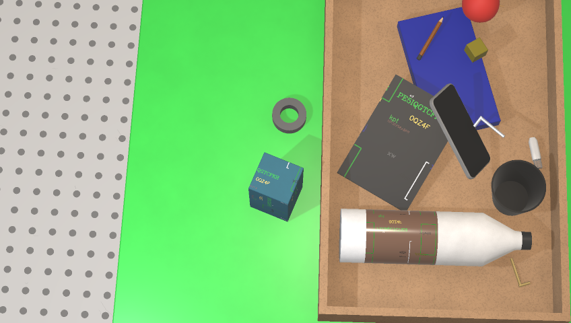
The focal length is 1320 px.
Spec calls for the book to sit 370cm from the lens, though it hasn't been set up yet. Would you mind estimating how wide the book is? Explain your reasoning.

Depth ≈ 221.9 cm
Opposite edges: (366, 123), (434, 163)
Size in pixels = √((434 − 366)² + (163 − 123)²) = 79 px
Real size = depth × size in pixels ÷ focal length = 221.9 × 79 ÷ 1320 = 13.3 cm
